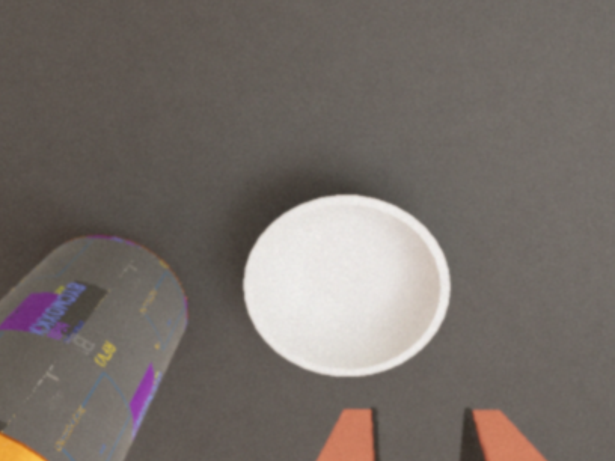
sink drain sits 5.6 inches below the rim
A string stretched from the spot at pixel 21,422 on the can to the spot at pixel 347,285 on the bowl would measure 5.4 inches.
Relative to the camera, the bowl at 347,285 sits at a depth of 10 inches.
